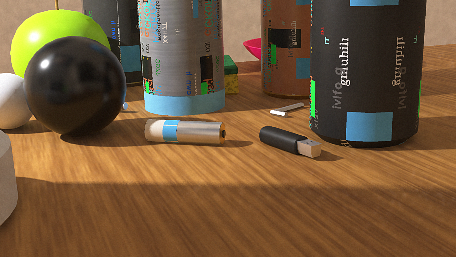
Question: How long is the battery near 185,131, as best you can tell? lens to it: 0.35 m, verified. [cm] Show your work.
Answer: Depth = 35.0 cm (as stated)
Edges: (144, 129), (225, 133)
Size in pixels = √((225 − 144)² + (133 − 129)²) = 81 px
Focal length ≈ 560 px
Real size = depth × size in pixels / focal length = 35.0 × 81 / 560 = 5.1 cm
